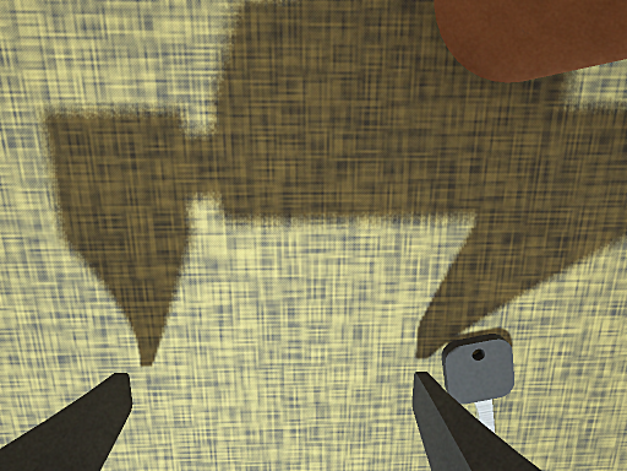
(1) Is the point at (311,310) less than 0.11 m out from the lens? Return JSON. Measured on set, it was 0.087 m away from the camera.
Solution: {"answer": true}
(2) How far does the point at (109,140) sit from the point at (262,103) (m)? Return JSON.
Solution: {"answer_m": 0.03}
